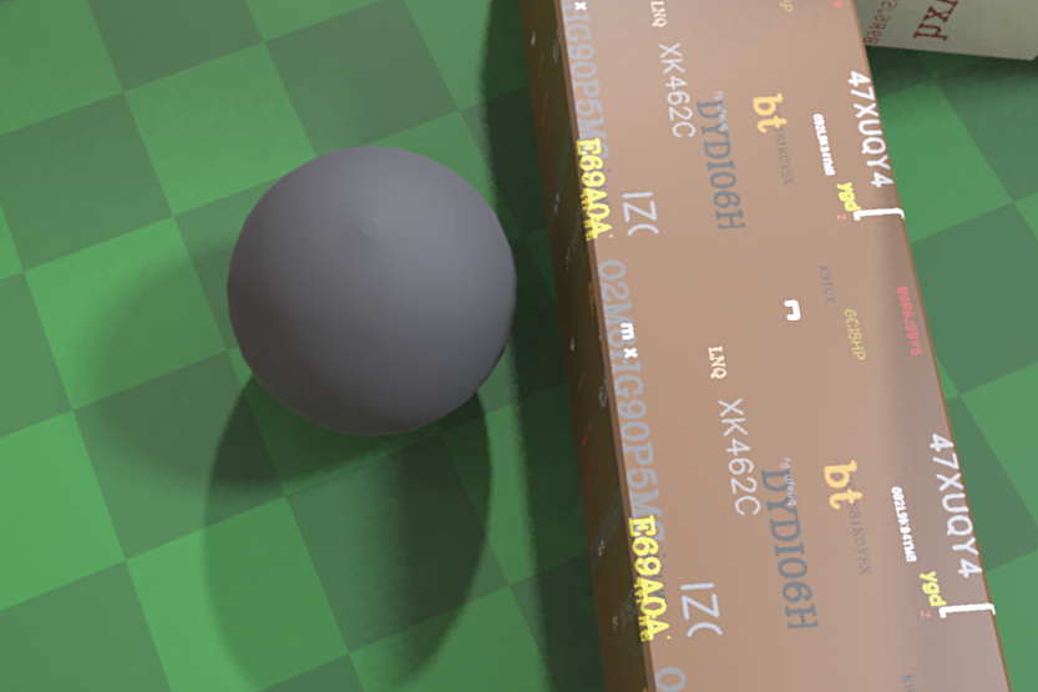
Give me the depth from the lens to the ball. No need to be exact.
20 centimetres
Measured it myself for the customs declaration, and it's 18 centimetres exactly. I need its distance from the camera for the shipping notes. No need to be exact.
18 centimetres
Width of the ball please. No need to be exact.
4 centimetres
